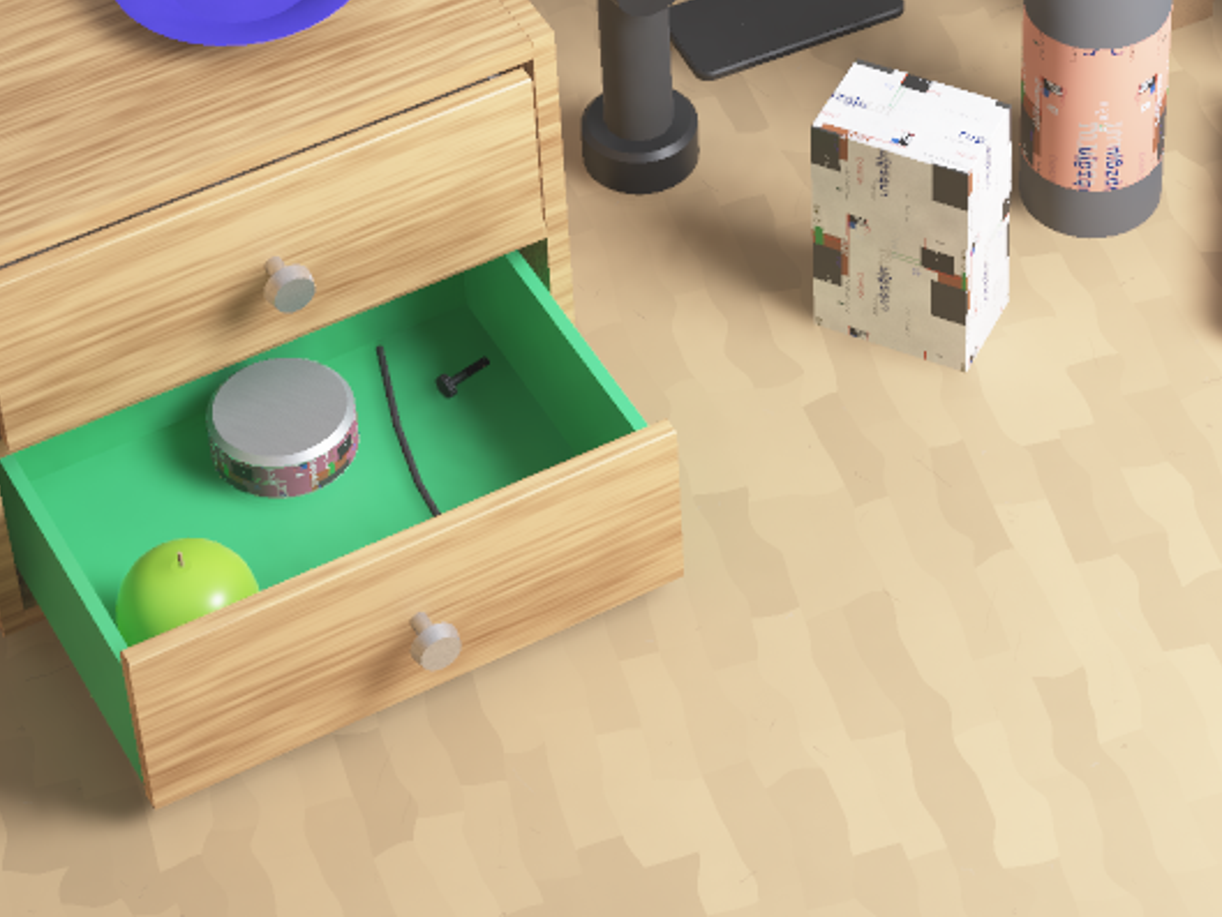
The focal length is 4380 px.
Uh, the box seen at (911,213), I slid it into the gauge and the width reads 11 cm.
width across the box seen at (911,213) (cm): 11
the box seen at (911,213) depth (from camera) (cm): 245
